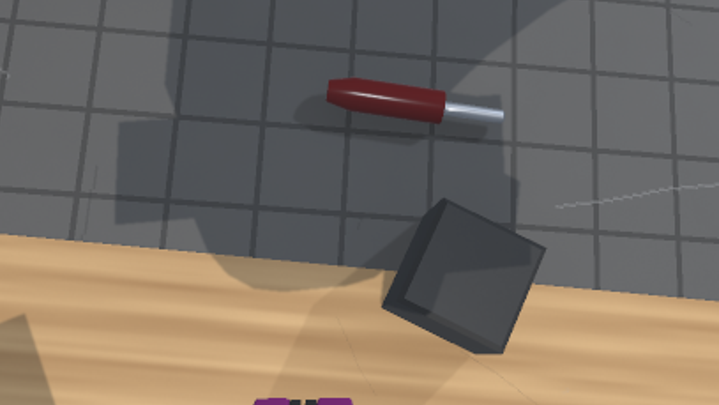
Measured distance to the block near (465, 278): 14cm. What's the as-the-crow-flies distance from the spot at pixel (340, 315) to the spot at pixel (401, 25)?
I get 7cm.

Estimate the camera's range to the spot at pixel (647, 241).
17cm from the camera.

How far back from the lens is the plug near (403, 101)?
Depth: 16cm.

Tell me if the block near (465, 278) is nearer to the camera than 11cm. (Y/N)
N

